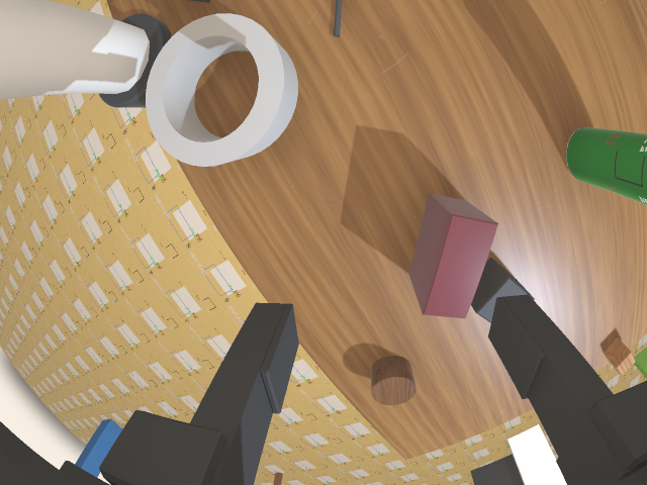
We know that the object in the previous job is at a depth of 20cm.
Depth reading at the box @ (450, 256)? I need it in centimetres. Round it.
18cm
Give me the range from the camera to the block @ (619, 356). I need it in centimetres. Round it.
25cm
